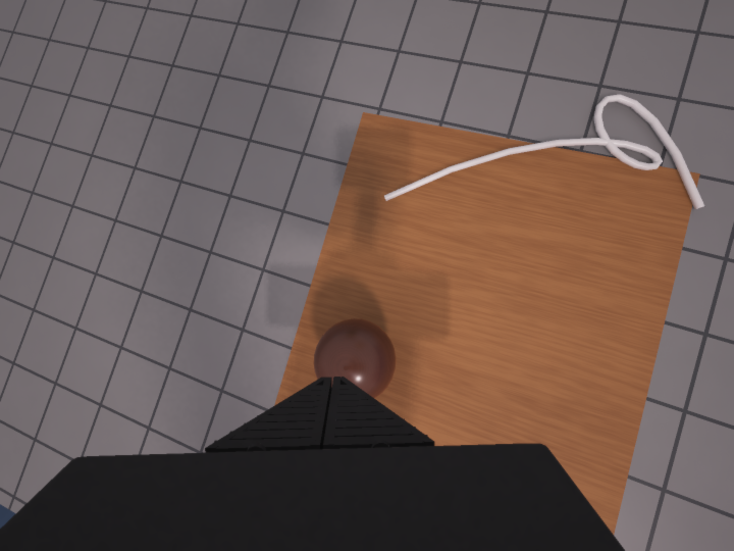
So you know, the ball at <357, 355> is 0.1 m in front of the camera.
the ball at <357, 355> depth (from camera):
0.1 m
